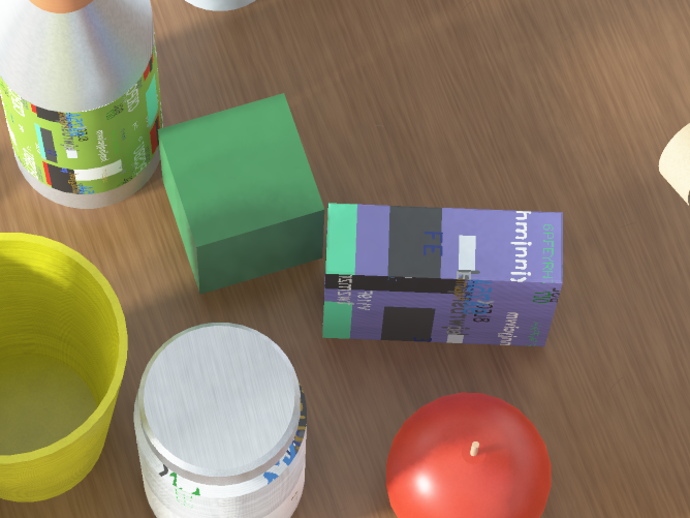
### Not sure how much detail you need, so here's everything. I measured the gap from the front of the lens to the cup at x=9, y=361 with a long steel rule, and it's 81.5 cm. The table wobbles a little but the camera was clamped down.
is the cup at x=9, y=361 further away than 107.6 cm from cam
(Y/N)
N

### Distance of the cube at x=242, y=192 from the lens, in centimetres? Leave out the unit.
79.7

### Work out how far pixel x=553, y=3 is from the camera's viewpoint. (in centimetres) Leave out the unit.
86.8

